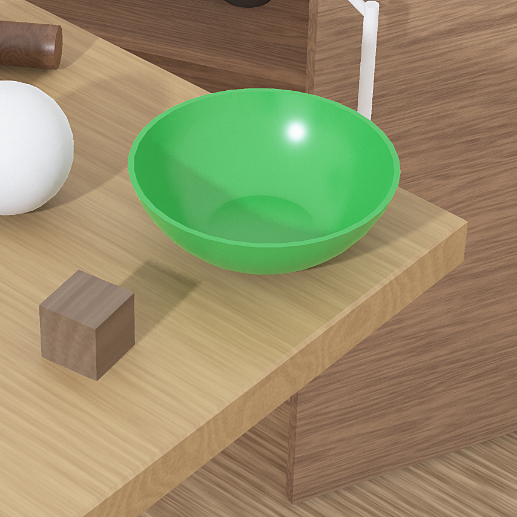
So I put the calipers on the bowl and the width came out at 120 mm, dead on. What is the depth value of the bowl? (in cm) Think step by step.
True span = 12.0 cm (from the question)
Edge pixels: (131, 181), (398, 181)
Span in the image = 398 − 131 = 267 px
Focal length ≈ 2070 px
Depth = focal length × true span ÷ span in the image = 2070 × 12.0 ÷ 267 = 93.0 cm
